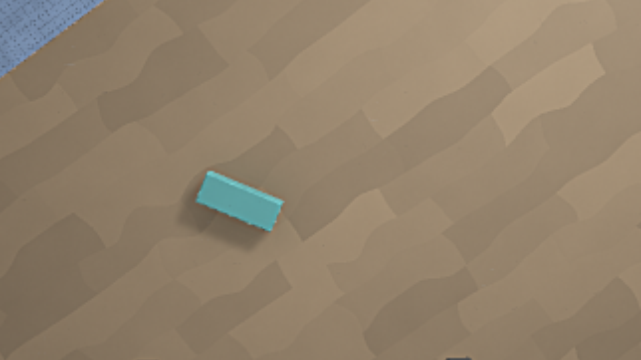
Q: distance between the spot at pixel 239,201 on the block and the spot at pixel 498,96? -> 241 mm.
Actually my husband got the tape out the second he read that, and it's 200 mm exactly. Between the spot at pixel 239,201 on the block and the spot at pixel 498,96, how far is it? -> 200 mm.
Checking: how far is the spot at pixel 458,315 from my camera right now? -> 335 mm.
